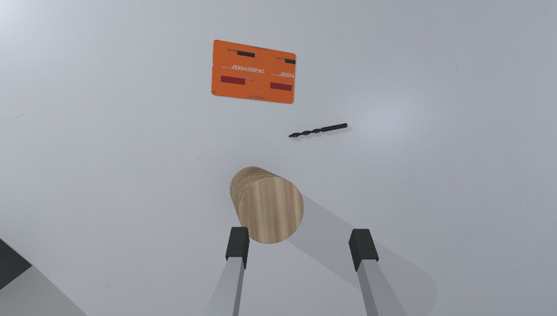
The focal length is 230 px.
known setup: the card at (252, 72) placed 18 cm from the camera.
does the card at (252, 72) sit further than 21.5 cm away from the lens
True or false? False.
